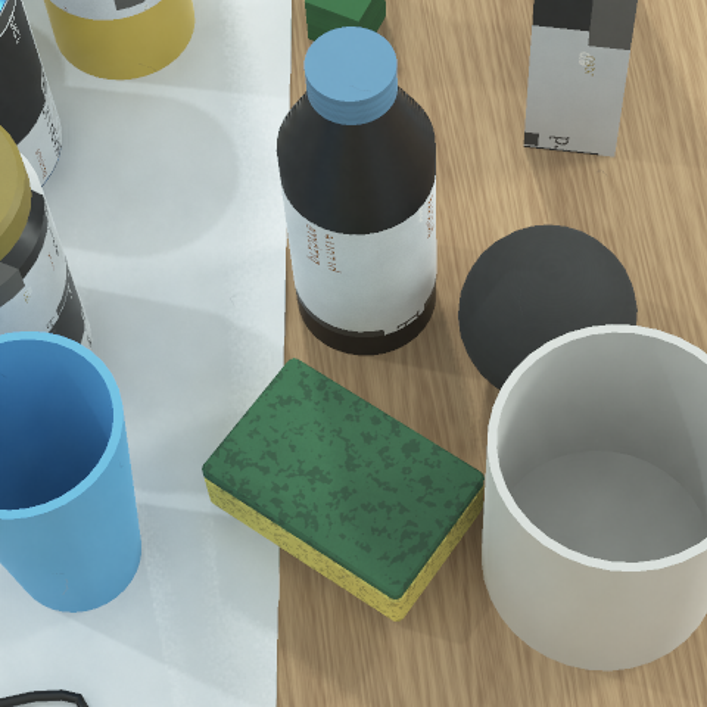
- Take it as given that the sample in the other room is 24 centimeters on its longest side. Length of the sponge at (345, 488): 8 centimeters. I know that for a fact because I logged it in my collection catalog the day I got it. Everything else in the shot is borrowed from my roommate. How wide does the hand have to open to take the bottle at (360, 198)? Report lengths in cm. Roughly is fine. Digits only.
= 5
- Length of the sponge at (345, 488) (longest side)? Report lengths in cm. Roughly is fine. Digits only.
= 8
